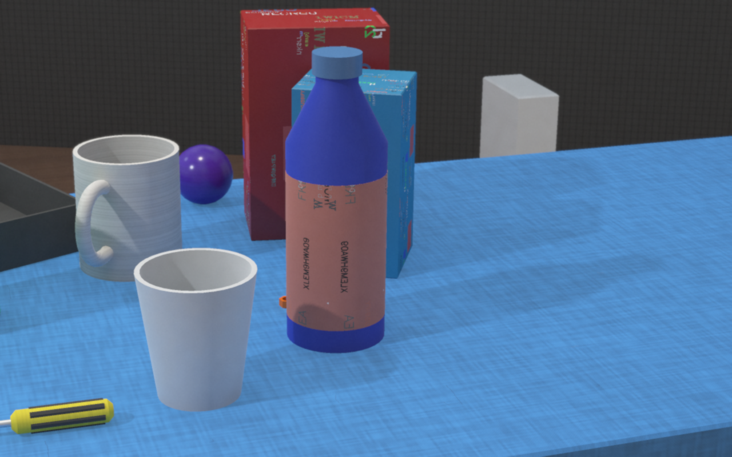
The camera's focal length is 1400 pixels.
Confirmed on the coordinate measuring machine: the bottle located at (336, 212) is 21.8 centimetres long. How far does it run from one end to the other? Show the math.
Physical size ≈ 21.8 cm (from the question)
No estimate is needed, so the answer is 21.8 cm.
